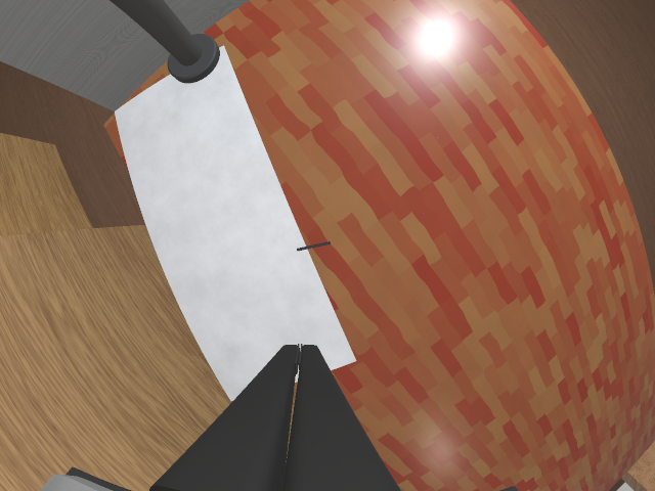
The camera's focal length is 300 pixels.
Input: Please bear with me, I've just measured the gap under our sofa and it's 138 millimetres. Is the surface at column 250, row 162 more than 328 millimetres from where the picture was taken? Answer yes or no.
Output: Yes
